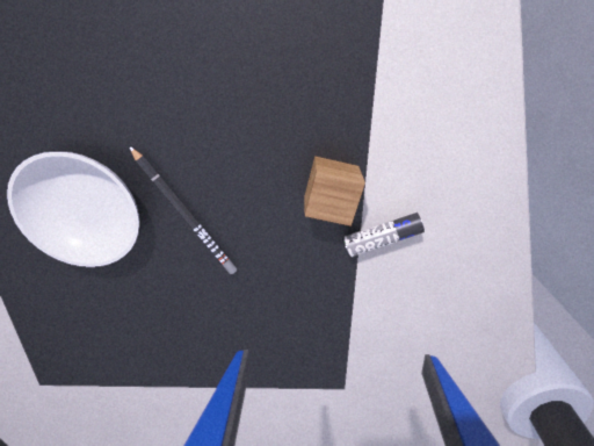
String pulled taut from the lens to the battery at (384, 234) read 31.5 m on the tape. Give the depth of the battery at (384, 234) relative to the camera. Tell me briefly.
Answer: About 31.5cm, going by the photo. Is 31.5 m a typo?
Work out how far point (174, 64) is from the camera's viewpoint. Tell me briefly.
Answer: About 27.2cm.
